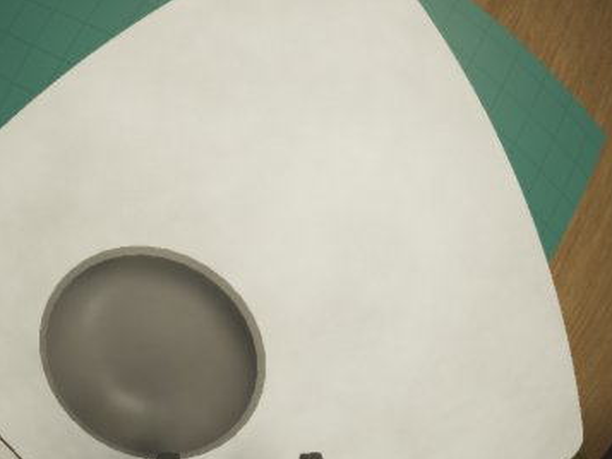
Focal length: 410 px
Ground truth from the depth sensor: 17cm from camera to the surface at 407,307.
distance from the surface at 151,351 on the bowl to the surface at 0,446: 11.3cm
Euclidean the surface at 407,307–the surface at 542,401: 11cm
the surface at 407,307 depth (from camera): 17cm
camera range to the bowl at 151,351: 15.3cm
